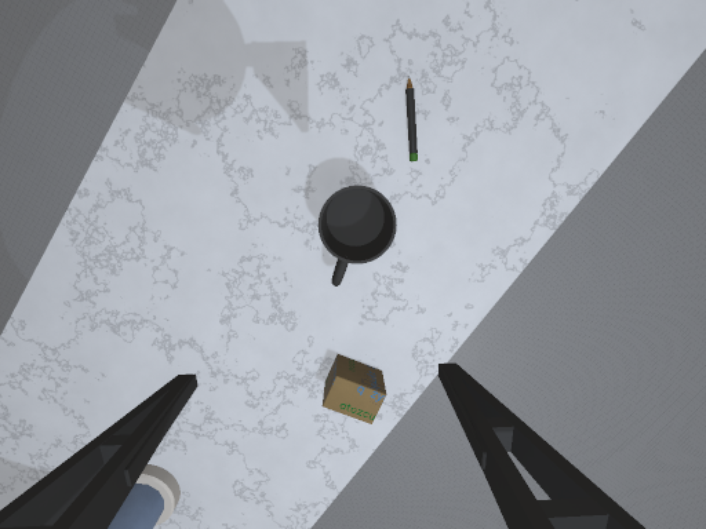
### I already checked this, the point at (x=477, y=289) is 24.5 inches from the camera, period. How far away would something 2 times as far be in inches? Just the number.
49

